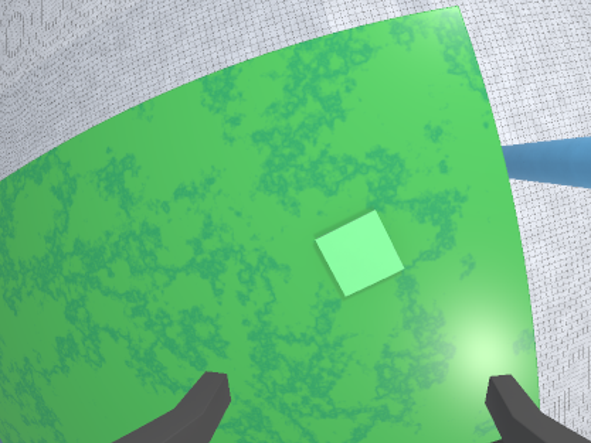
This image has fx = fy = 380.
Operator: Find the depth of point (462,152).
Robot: Point (462,152) sits about 388 mm away.
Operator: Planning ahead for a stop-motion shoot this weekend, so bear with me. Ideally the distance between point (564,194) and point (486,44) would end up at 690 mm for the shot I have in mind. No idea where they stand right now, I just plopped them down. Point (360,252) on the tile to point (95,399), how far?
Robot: It comes to 524 mm.
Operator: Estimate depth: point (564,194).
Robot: Depth: 1162 mm.
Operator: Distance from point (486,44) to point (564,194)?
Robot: Somewhere around 644 mm.
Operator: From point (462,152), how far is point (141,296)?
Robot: It comes to 454 mm.
